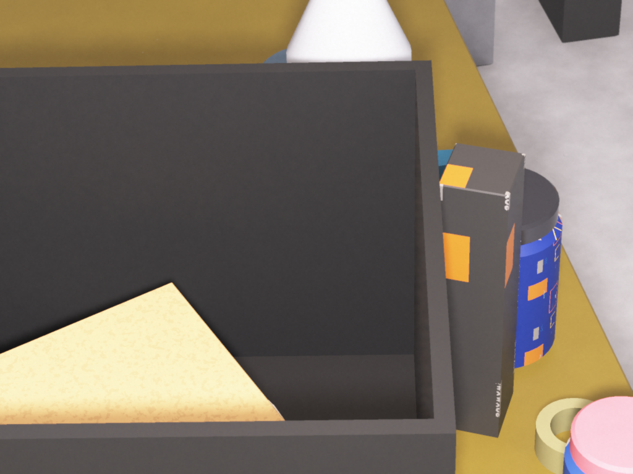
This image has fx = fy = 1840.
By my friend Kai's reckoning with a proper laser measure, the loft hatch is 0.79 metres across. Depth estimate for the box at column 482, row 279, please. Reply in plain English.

The box at column 482, row 279 sits about 1.043 metres away.

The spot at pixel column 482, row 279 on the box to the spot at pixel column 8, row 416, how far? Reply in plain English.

roughly 0.275 metres

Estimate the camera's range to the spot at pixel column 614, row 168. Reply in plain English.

Somewhere near 2.411 metres.

